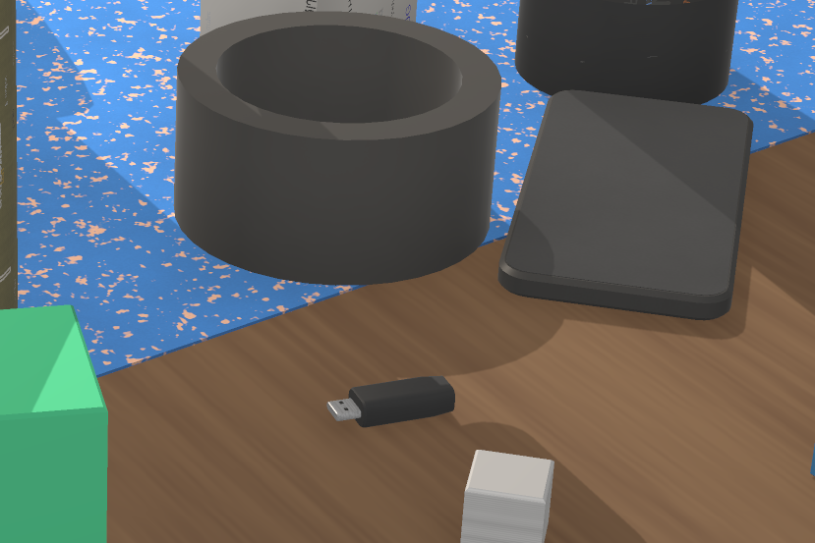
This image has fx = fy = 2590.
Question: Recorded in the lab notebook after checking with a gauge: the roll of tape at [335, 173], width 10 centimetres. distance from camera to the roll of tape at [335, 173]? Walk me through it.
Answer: True span = 10.0 cm, as given
Edge pixels: (175, 138), (494, 158)
Span in pixels = sqrt((494 - 175)^2 + (158 - 138)^2) = 320 px
Depth = focal length * true span / span in pixels = 2590 * 10.0 / 320 = 80.9 cm
